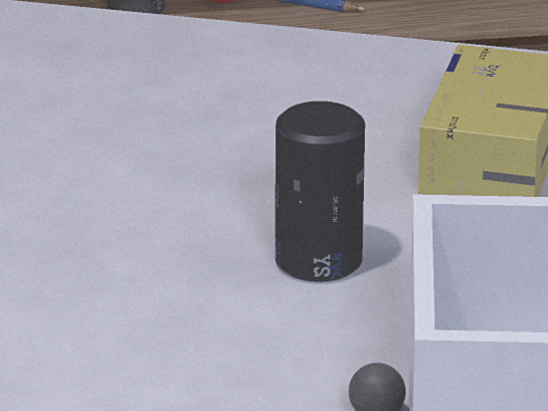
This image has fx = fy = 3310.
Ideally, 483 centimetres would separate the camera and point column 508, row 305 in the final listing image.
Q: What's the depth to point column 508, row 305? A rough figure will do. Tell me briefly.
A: Looks like 236 centimetres.
